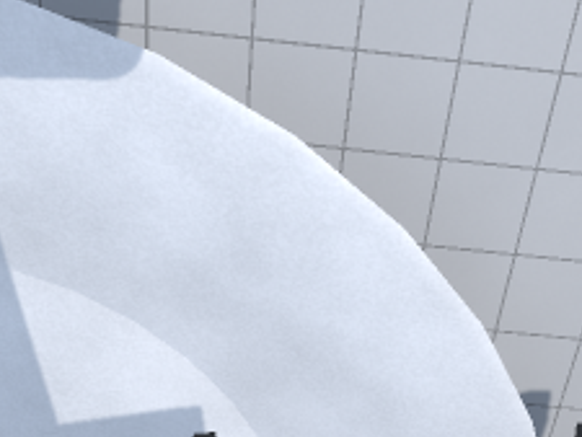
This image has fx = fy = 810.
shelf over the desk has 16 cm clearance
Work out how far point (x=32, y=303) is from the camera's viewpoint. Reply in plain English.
The depth of point (x=32, y=303) is 15.3 cm.
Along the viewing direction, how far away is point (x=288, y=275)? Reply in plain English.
Relative to the camera, point (x=288, y=275) sits at a depth of 13.6 cm.
